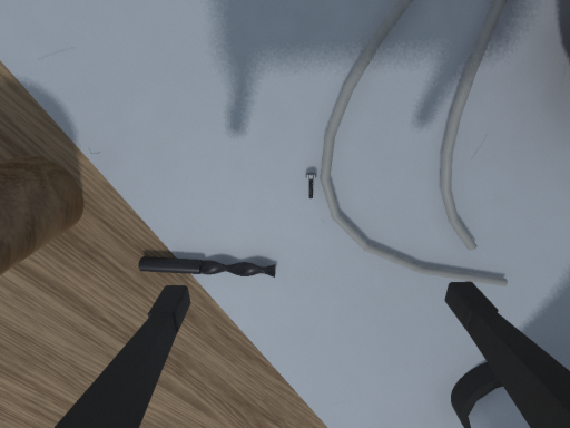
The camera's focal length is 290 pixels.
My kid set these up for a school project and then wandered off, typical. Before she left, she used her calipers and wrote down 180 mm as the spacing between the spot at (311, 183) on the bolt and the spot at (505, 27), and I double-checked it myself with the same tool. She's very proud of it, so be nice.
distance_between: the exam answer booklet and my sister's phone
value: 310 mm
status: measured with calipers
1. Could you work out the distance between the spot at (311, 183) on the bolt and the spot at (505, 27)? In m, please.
It comes to 0.18 metres.
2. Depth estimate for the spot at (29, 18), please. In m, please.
The depth is 0.205 metres.
